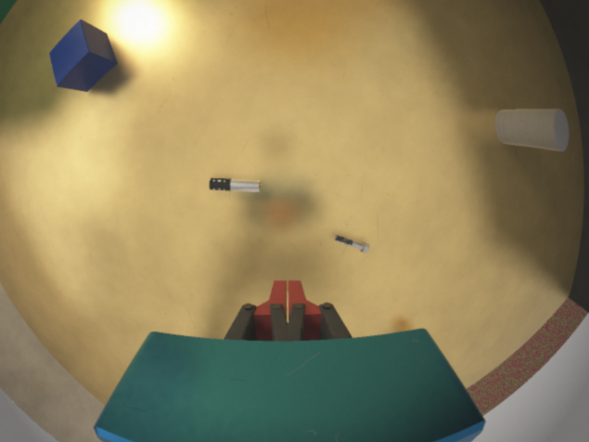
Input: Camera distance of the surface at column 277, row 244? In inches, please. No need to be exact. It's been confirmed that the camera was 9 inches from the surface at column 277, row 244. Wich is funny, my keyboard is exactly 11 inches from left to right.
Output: 9 inches
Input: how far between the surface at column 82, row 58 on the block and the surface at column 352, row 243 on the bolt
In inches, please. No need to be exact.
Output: 12 inches
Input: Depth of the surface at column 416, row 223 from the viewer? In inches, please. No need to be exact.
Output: 9 inches
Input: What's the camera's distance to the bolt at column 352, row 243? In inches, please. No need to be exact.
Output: 9 inches
